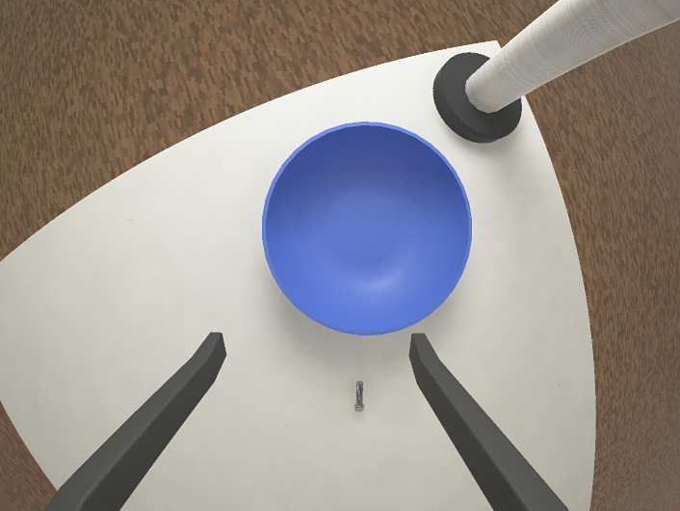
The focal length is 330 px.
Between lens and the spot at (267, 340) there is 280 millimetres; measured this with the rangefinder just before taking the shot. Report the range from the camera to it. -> 280 millimetres.
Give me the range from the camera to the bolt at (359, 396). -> 284 millimetres.
